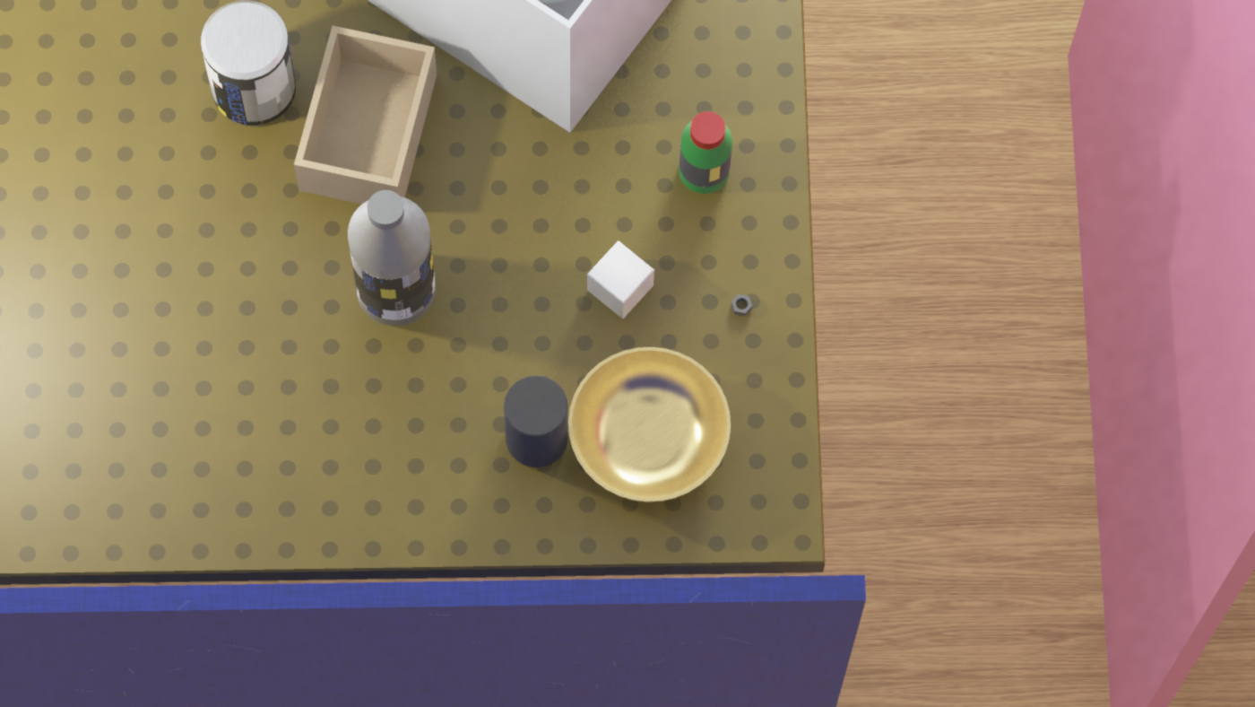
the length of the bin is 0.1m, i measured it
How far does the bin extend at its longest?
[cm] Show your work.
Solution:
Real span: about 10.0 cm (as stated)
No estimate is needed, so the answer is 10.0 cm.
